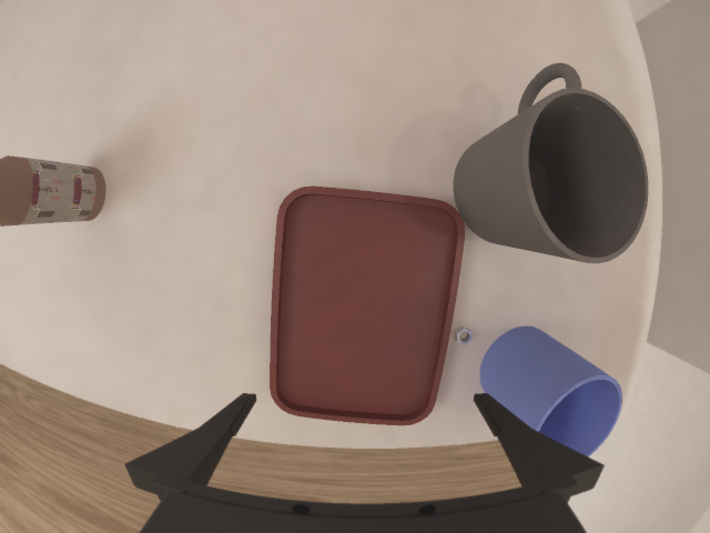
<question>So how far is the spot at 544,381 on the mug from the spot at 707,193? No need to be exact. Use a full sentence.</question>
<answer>The segment joining the spot at 544,381 on the mug and the spot at 707,193 has a length of 57 cm.</answer>
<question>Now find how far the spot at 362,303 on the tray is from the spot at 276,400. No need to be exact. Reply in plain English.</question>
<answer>Straight-line distance, the spot at 362,303 on the tray to the spot at 276,400: 11 cm.</answer>
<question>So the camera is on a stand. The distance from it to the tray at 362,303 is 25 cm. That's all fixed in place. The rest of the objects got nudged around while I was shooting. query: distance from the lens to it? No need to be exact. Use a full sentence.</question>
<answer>In camera coordinates, the tray at 362,303 has a depth of 25 cm.</answer>
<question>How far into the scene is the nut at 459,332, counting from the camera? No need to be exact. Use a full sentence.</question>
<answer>The depth of the nut at 459,332 is 25 cm.</answer>
